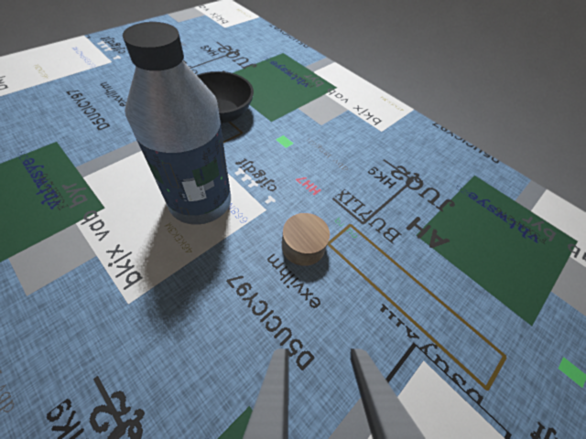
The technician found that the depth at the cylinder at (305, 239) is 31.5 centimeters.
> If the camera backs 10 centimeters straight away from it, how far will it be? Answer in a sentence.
It works out to 41.5 centimeters.
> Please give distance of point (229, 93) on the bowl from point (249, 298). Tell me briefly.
Straight line: 34.2 centimeters.
